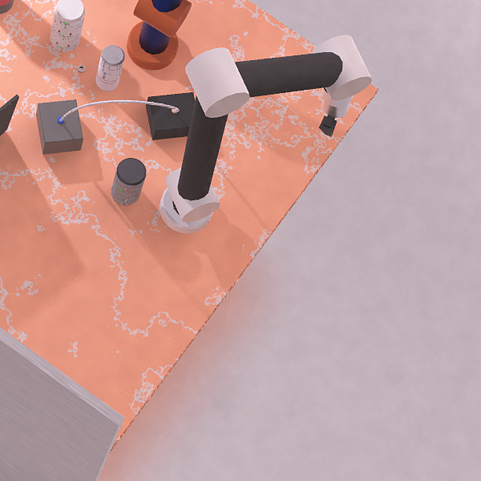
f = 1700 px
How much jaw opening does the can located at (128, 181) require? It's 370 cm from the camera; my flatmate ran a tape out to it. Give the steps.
Depth = 370.0 cm (your figure)
Endpoints: (114, 177), (142, 186)
Span in pixels = sqrt((142 - 114)**2 + (186 - 177)**2) = 29 px
Actual span = depth * span in pixels / focal length = 370.0 * 29 / 1700 = 6.3 cm
